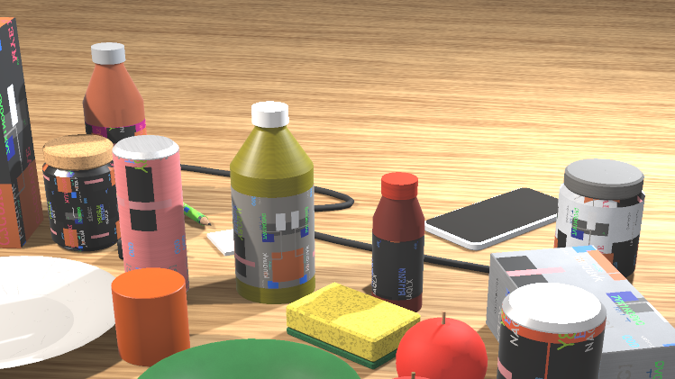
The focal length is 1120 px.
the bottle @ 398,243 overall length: 0.11 metres
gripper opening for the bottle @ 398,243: 0.04 metres
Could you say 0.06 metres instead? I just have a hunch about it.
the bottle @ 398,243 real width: 0.04 metres
